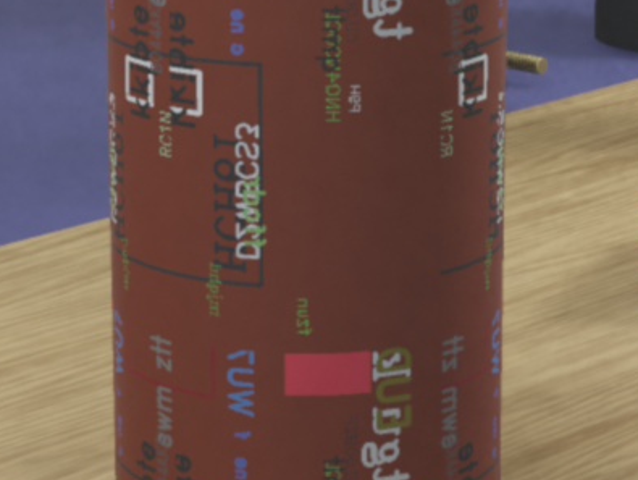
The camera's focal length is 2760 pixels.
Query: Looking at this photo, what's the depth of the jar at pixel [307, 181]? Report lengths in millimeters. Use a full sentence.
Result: The z-distance from the camera to the jar at pixel [307, 181] is 484 millimeters.
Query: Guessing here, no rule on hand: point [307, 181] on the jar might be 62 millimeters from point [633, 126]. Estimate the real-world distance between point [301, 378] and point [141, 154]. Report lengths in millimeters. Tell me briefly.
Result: The distance from point [301, 378] to point [141, 154] is 50 millimeters.
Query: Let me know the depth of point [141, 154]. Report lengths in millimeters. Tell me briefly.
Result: Along the camera's viewing axis, point [141, 154] is 498 millimeters out.
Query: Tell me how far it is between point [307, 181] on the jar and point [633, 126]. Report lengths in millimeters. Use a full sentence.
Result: In the real scene, point [307, 181] on the jar and point [633, 126] are separated by 400 millimeters, point to point.
